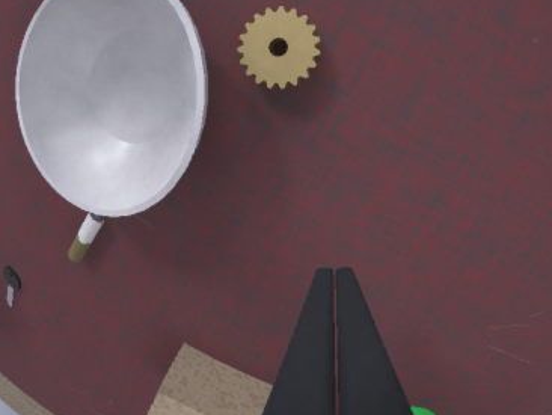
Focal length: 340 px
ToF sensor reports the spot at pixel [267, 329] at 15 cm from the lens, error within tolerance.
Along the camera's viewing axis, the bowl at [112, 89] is 12 cm out.
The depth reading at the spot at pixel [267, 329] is 15 cm.
